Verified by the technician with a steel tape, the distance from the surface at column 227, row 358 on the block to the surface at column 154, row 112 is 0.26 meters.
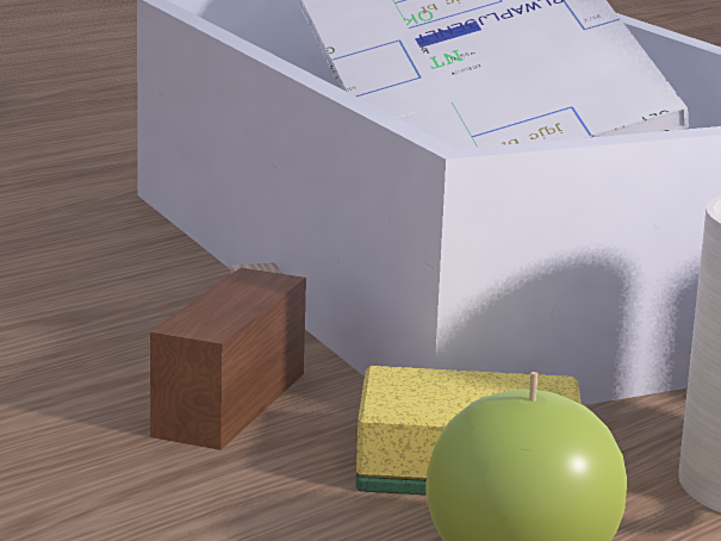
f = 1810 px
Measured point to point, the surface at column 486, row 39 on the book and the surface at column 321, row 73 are 0.15 meters apart.
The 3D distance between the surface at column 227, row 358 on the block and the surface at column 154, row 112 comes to 0.26 meters.
